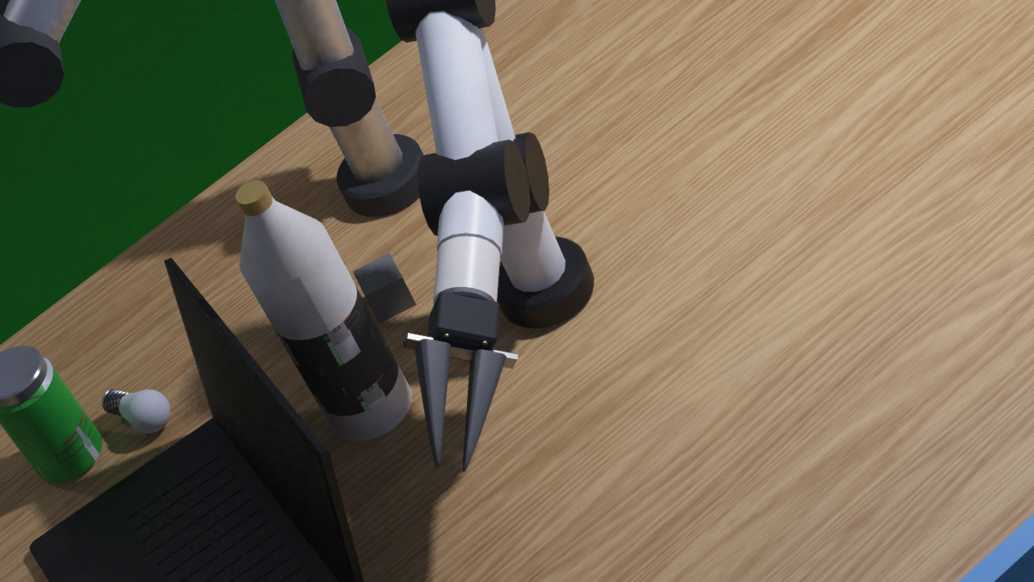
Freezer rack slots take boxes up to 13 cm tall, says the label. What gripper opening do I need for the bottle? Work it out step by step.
Distance from the camera ≈ 214.4 cm
Opposite edges: (274, 330), (355, 286)
Size in pixels = √((355 − 274)² + (330 − 286)²) = 92 px
Focal length ≈ 2270 px
True size = distance from the camera × size in pixels ÷ focal length = 214.4 × 92 ÷ 2270 = 8.7 cm
